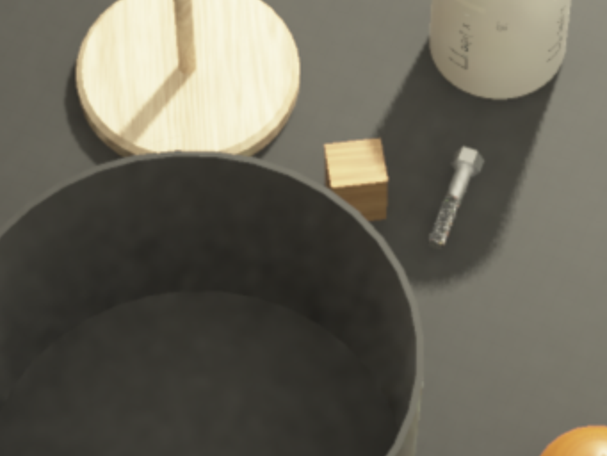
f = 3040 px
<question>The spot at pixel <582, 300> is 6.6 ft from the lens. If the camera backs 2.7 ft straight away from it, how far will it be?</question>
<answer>Going by the figure you gave, it's 9.3 ft.</answer>
